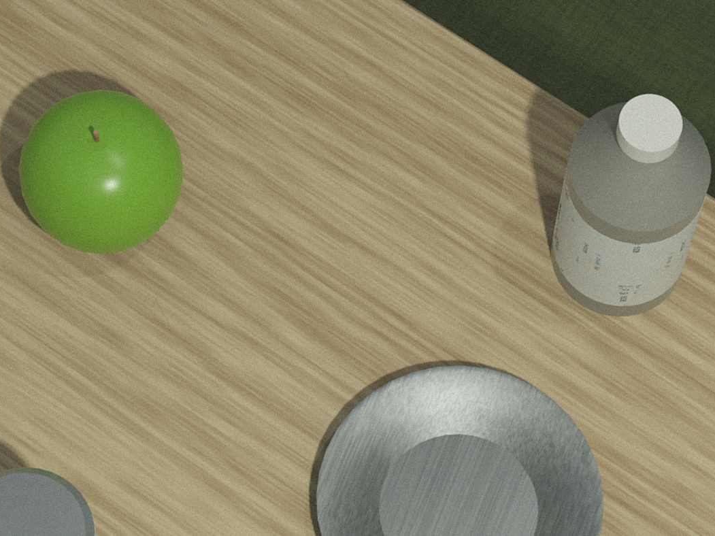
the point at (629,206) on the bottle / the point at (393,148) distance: 19 centimeters
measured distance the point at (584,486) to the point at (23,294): 30 centimeters
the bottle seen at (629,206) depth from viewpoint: 150 centimeters
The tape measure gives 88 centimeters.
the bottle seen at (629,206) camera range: 88 centimeters
